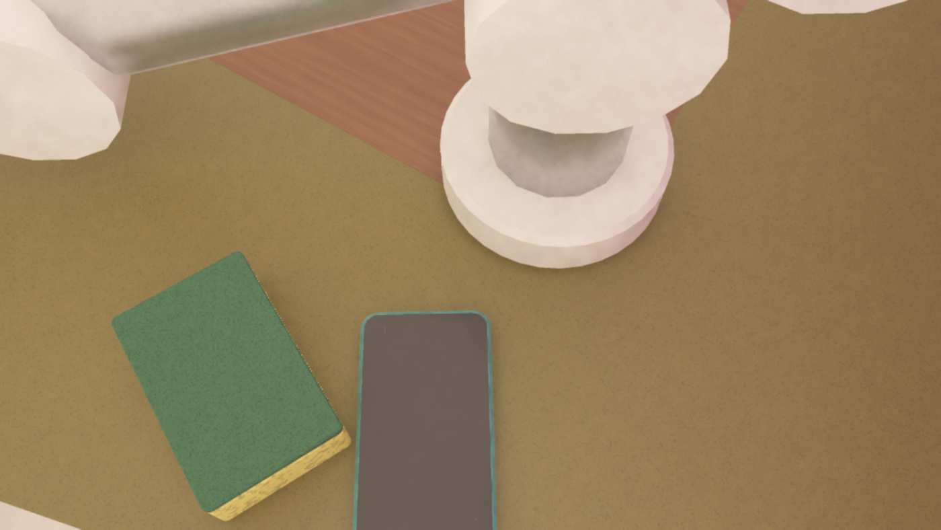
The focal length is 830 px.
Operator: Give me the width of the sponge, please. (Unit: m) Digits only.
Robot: 0.073
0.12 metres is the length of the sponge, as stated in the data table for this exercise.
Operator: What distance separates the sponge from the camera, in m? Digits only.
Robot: 0.415
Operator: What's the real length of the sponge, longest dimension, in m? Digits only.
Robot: 0.12
